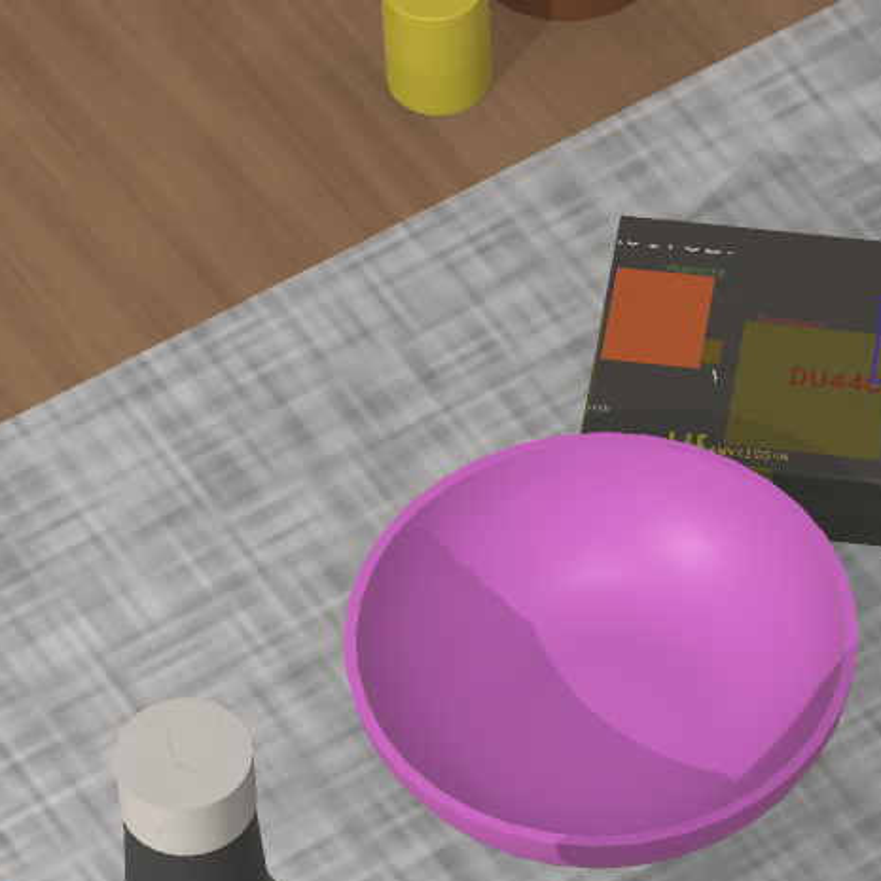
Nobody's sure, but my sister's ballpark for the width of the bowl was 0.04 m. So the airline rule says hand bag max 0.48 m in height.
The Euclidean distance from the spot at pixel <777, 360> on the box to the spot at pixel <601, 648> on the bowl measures 0.09 m.
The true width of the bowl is 0.13 m.
